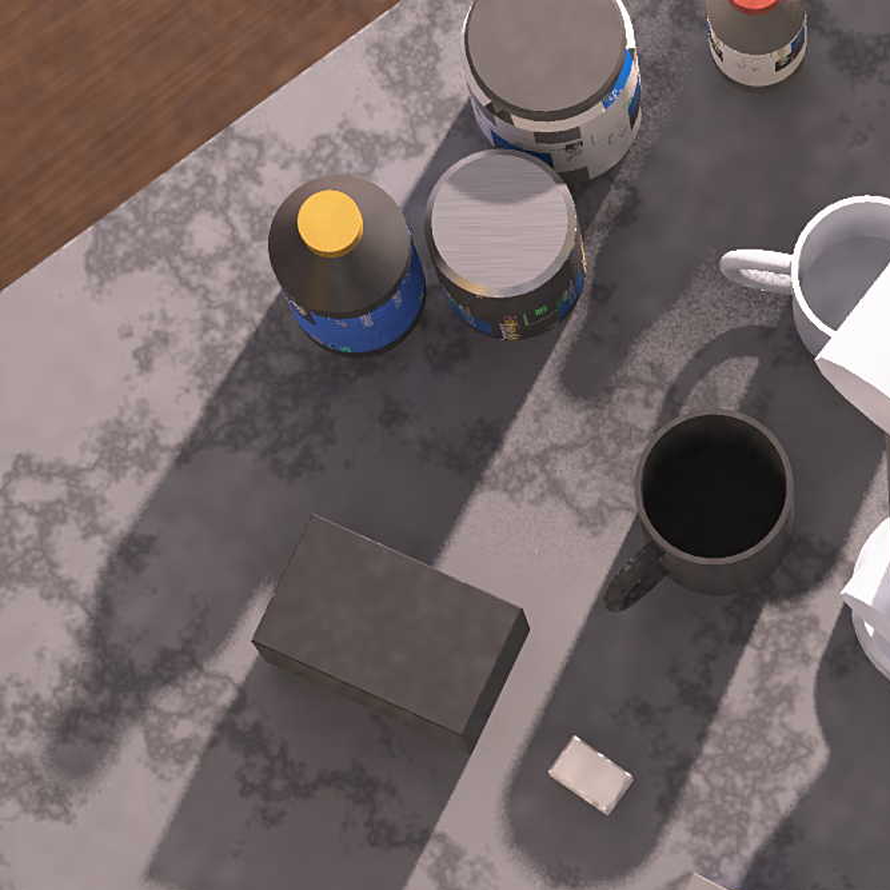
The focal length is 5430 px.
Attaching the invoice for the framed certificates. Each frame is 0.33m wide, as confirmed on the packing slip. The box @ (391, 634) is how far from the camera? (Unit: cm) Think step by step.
Physical size ≈ 7.5 cm
Edge pixels: (359, 704), (423, 563)
Size in pixels = √((423 − 359)² + (704 − 563)²) = 155 px
Depth = focal length × physical size ÷ size in pixels = 5430 × 7.5 ÷ 155 = 262.7 cm
